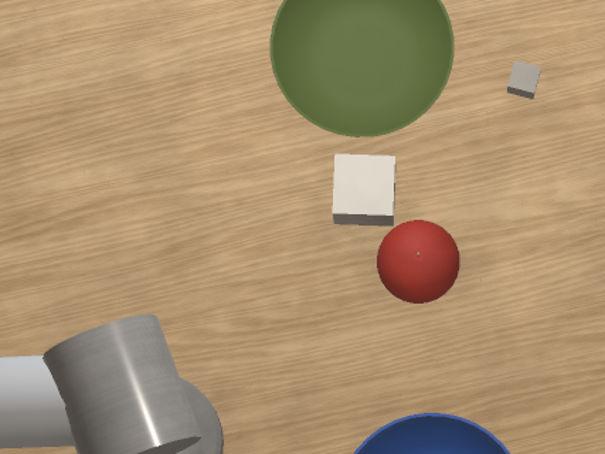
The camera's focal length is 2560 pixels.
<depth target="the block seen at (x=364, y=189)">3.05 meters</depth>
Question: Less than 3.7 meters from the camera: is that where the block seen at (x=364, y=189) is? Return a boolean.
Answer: True

